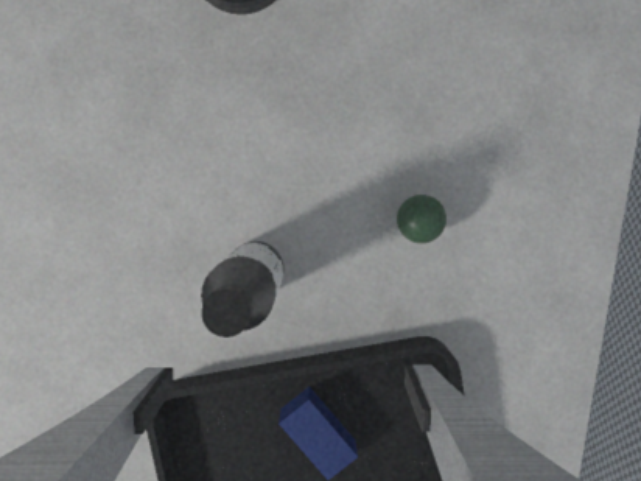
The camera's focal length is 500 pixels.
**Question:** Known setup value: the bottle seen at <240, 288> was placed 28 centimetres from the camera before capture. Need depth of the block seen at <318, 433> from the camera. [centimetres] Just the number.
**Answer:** 39.5

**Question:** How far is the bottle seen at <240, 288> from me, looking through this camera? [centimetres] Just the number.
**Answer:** 28

